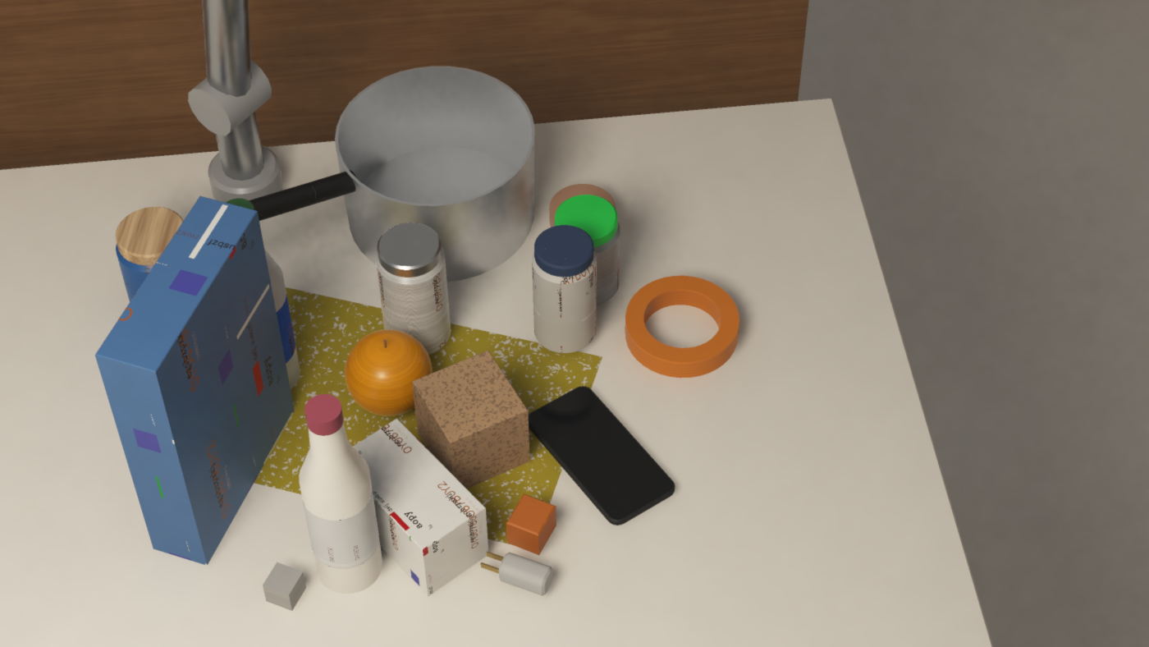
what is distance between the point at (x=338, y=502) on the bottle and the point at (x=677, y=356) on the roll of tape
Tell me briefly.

Looks like 0.41 meters.

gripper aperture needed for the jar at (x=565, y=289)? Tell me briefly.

0.06 meters wide.

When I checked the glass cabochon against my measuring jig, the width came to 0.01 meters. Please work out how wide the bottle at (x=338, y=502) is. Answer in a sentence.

It measures about 0.06 meters.

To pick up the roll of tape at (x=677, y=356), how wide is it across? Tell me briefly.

About 0.11 meters.

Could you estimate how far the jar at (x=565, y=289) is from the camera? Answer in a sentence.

I'd estimate 1.86 meters.

